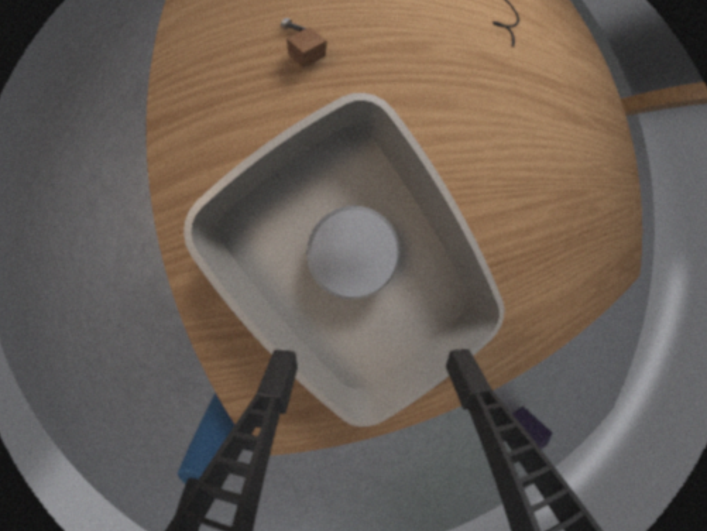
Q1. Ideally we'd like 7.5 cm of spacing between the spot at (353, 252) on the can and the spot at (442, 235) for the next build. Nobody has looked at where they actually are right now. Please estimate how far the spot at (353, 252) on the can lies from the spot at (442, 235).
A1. 10 cm

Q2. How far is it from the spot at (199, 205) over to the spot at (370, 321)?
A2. 20.3 cm

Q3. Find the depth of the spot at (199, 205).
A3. 16.2 cm

